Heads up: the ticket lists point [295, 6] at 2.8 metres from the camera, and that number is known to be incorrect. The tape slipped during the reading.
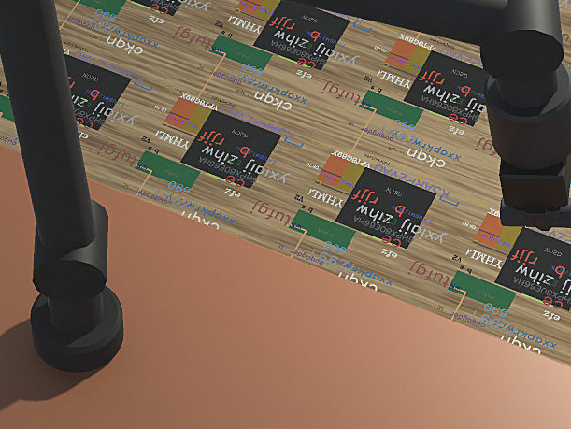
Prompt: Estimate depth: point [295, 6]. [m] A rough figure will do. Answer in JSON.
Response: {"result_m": 3.2}

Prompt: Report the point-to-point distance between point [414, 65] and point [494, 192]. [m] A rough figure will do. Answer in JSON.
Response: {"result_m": 0.2}

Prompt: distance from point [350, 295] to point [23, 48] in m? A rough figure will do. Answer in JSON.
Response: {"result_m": 0.5}

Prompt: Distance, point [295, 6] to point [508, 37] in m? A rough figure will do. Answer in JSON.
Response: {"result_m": 1.6}

